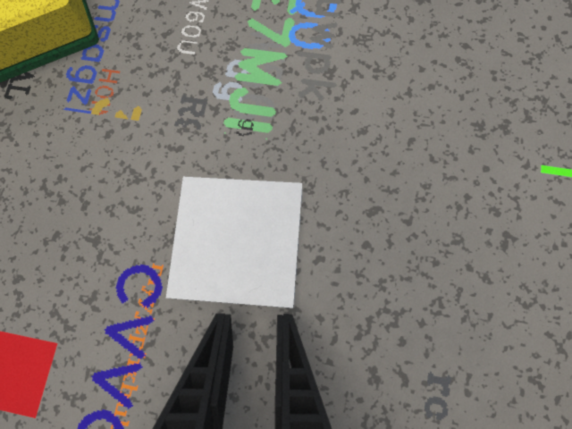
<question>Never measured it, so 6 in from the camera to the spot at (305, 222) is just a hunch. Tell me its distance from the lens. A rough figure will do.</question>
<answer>About 7 in</answer>
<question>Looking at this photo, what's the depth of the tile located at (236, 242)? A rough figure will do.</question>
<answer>About 7 in</answer>
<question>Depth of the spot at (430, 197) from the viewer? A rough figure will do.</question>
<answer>About 7 in</answer>
